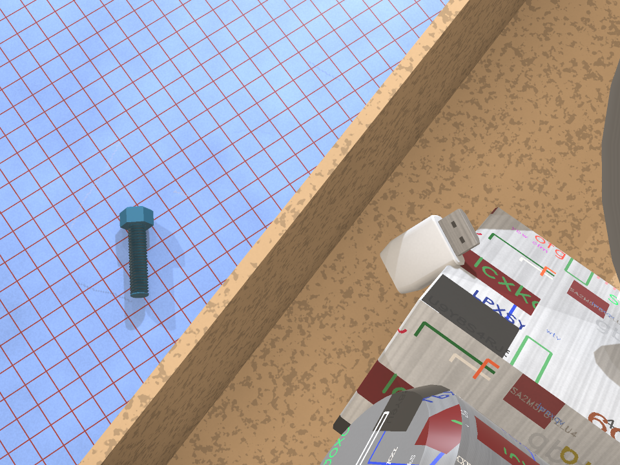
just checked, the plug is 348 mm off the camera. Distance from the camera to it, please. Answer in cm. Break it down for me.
Distance from the camera = 34.8 cm (your figure)
So the depth is 34.8 cm.
